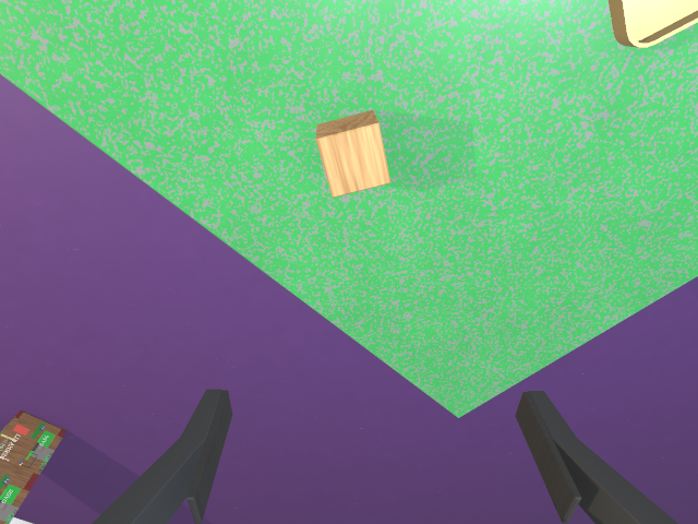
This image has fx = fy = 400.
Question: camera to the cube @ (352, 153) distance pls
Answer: about 31.7cm

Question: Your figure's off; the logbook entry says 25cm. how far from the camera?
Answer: 25cm

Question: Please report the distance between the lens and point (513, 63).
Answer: about 26.4cm

